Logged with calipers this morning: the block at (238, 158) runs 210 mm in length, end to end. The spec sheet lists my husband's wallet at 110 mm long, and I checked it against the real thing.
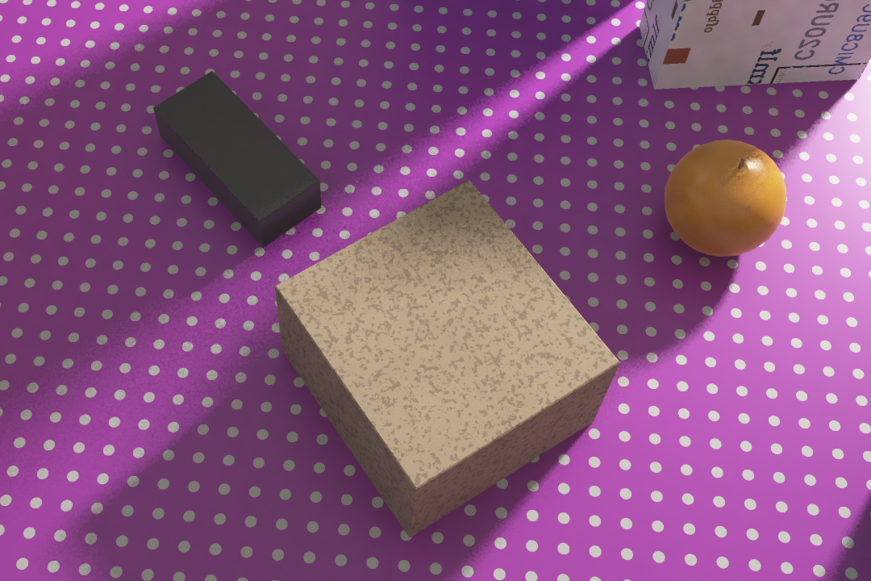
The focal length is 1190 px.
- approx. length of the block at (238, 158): 210 mm.
